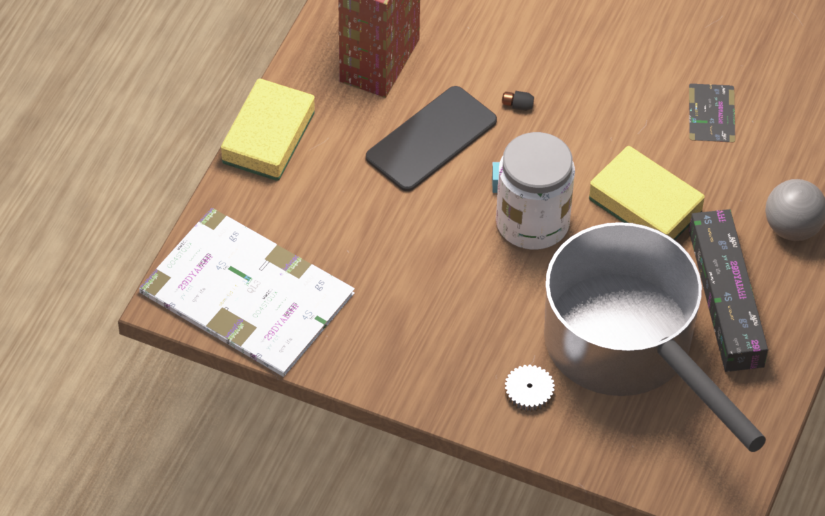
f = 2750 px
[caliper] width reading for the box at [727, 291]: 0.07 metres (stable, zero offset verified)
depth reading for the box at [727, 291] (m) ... 4.21
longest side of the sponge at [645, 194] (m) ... 0.16
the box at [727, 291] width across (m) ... 0.07
